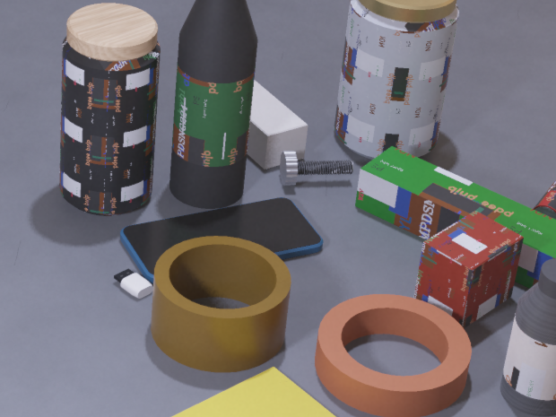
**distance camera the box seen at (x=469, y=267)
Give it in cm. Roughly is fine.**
121

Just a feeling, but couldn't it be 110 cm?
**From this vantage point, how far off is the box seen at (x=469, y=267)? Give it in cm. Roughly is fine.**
121

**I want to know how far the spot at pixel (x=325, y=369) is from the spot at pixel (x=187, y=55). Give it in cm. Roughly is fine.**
27

